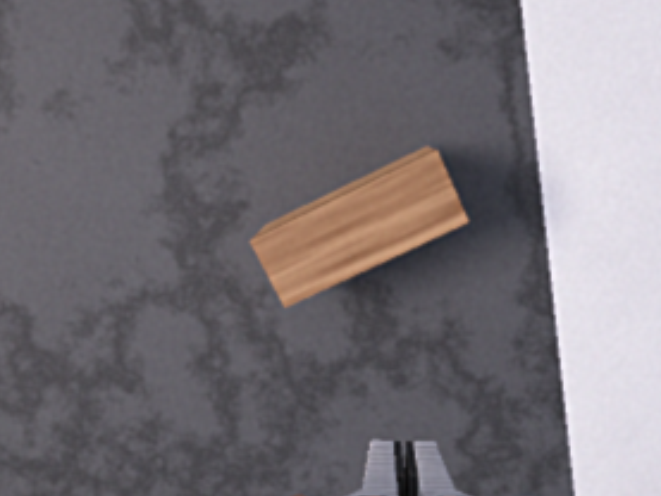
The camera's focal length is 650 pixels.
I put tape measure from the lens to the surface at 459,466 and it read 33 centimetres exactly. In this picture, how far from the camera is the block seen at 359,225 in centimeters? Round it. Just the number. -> 26
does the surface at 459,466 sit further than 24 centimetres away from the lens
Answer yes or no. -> Yes.
